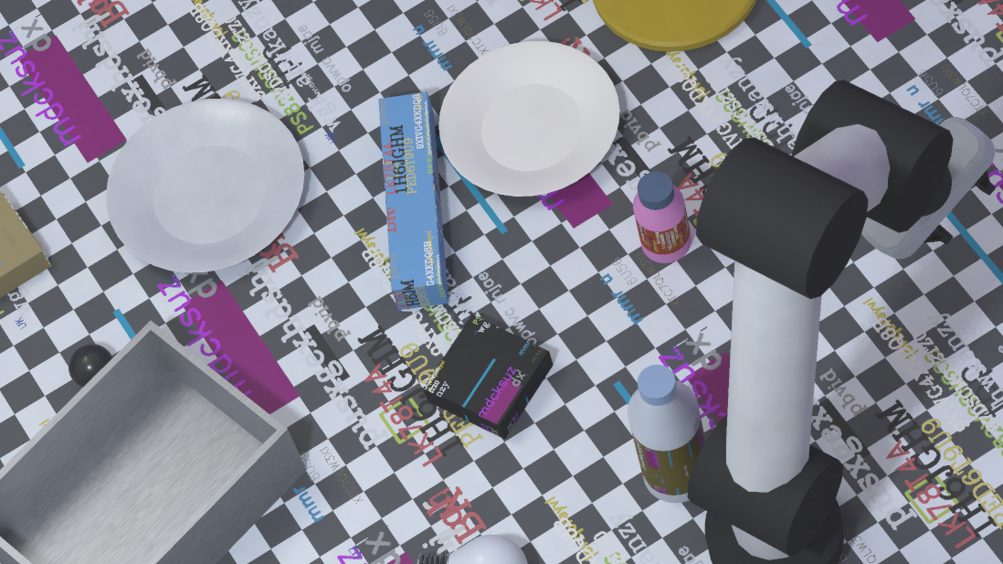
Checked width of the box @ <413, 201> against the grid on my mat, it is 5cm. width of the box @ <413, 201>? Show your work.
Real size = 5.0 cm (as stated)
So the width is 5.0 cm.
